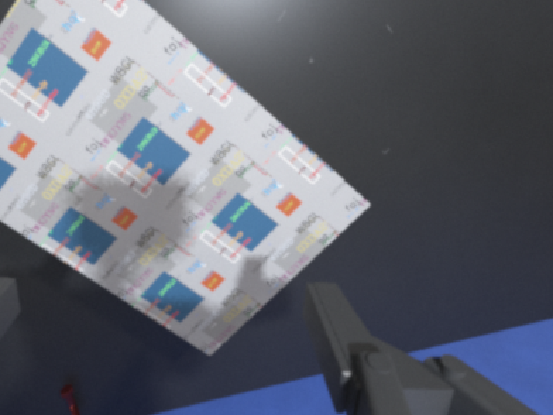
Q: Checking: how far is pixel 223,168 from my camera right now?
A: Approx. 16.5 cm
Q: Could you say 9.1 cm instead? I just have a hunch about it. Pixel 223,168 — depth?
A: Approx. 16.5 cm
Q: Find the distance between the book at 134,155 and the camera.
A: Approx. 15.3 cm
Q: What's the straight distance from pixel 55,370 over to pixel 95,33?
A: Approx. 22.5 cm
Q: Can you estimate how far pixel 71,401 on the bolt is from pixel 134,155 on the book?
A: Approx. 19.5 cm
